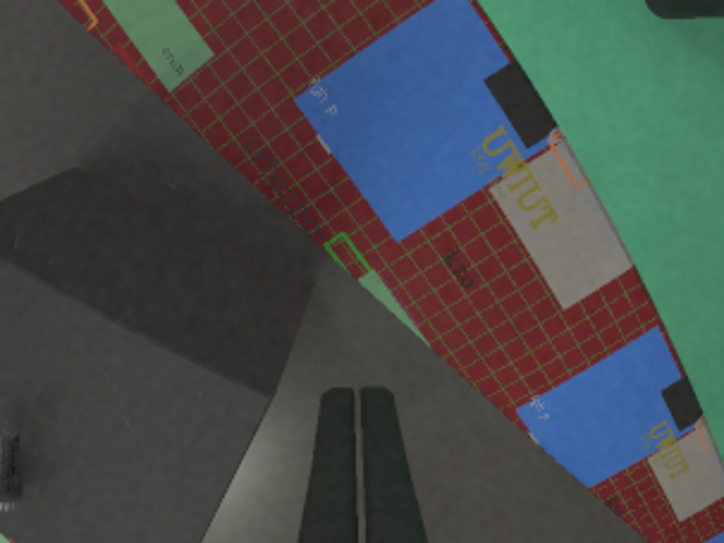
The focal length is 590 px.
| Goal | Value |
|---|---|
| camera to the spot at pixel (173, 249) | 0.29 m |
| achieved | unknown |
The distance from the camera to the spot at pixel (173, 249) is 0.19 m.
